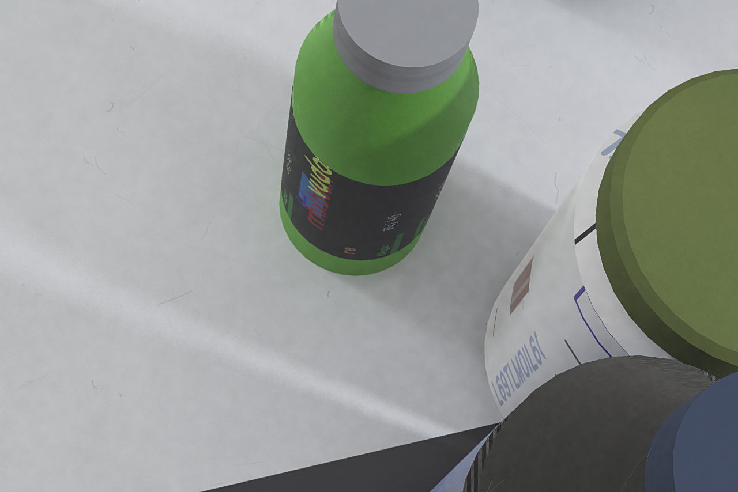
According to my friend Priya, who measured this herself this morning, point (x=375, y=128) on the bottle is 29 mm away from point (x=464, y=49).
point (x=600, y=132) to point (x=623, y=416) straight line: 210 mm
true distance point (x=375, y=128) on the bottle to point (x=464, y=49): 29 mm
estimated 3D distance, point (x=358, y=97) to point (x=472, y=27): 31 mm
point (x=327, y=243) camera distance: 373 mm
